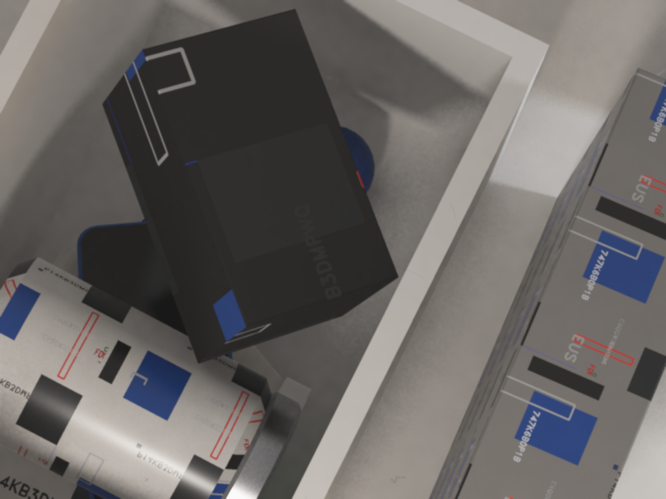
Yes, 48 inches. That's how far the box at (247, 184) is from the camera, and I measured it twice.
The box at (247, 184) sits 48 inches from the camera.
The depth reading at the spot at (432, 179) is 60 inches.
